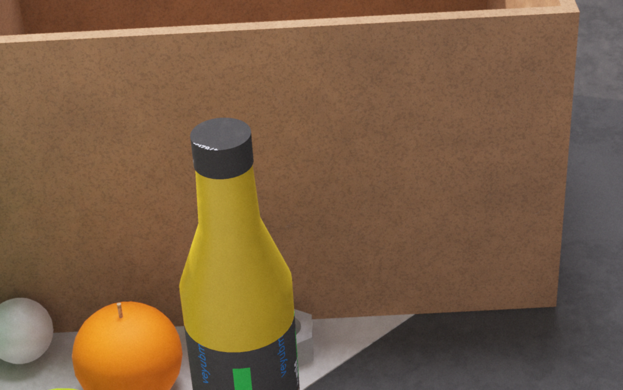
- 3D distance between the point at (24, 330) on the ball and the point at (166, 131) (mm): 162
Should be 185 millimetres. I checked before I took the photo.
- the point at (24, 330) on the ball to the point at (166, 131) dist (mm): 185
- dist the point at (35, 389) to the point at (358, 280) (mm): 252
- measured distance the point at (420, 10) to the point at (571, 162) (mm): 204
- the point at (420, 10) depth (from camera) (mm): 1222
